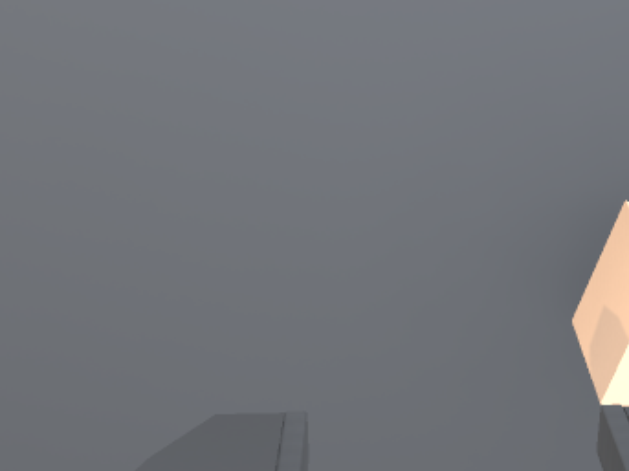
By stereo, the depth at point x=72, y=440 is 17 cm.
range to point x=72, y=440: 17 cm.
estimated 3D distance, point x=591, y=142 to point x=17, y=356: 10 cm.
